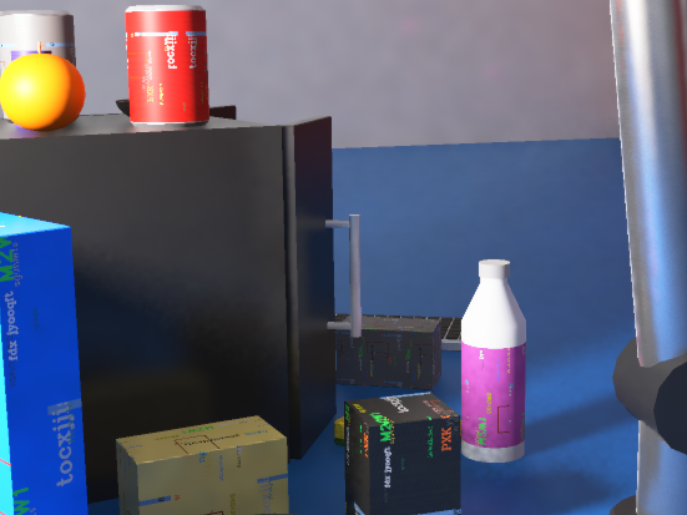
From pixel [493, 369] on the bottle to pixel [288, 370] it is 7.7in.
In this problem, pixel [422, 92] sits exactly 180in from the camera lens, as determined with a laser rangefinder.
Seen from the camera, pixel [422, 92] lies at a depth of 180in.
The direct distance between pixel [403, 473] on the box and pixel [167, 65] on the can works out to 16.9in.
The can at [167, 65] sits 40.9in from the camera.
